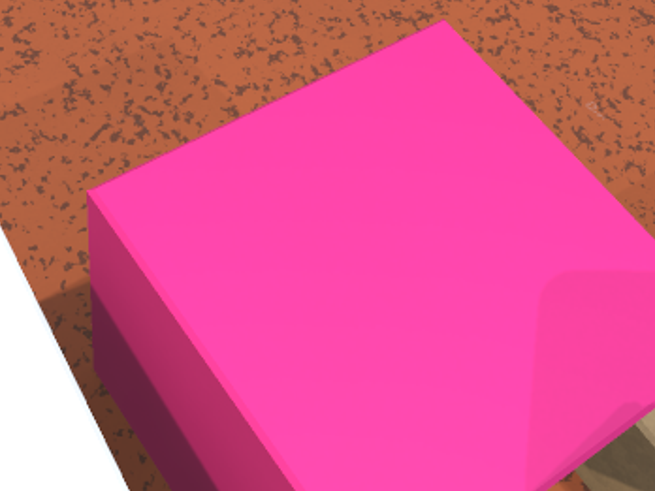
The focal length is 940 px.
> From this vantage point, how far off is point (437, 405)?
11.1 cm
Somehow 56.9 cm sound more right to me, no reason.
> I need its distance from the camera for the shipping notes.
11.1 cm
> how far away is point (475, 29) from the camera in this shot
22.8 cm
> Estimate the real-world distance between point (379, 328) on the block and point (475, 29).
13.3 cm
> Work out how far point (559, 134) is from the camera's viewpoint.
21.7 cm
